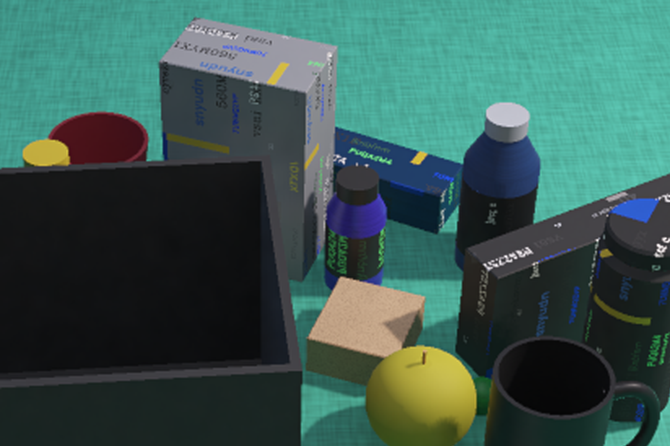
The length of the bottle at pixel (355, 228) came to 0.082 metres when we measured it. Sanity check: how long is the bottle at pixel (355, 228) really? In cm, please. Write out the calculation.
Real size = 8.2 cm (given)
There's nothing to calculate: the length is 8.2 cm.
